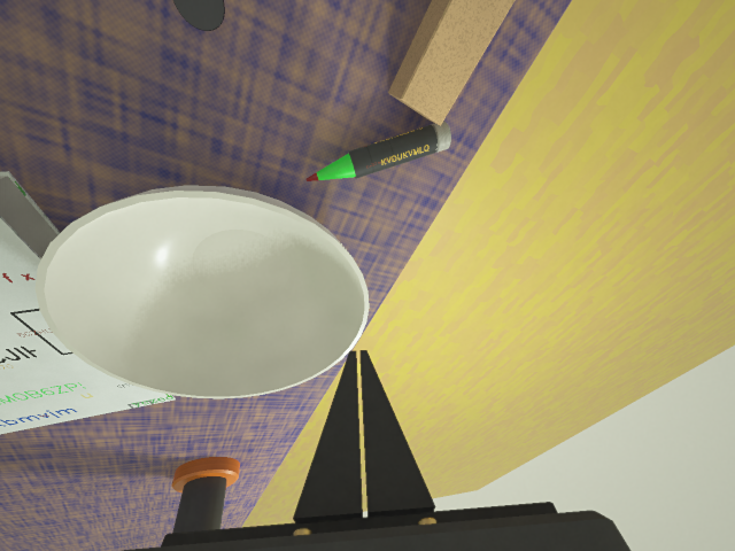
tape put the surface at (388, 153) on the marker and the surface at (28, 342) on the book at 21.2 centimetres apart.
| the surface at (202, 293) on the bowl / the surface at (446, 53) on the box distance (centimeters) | 17.2 |
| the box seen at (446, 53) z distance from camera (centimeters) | 10.3 |
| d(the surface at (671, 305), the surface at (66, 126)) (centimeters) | 213.1 |
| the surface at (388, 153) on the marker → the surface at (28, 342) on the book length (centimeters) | 21.2 |
